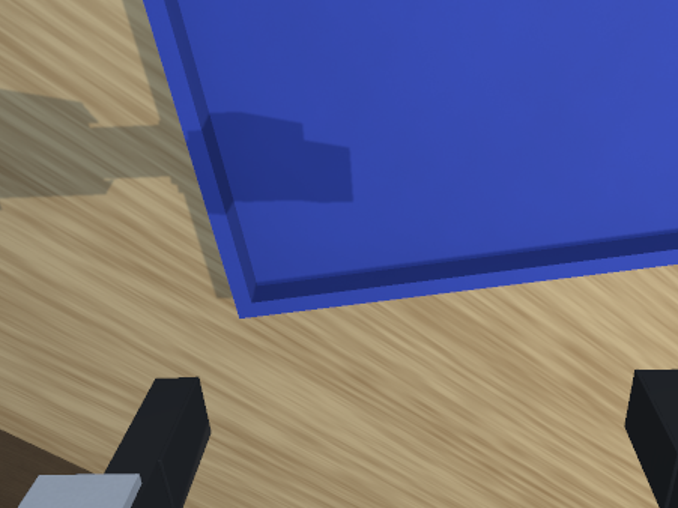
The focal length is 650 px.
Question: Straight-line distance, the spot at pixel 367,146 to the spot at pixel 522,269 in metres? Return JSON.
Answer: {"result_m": 0.079}

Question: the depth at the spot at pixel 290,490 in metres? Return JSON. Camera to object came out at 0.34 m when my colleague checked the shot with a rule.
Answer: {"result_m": 0.34}

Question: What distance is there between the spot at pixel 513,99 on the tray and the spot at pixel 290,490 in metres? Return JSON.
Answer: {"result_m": 0.226}

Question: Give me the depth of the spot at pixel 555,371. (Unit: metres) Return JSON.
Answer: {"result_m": 0.296}

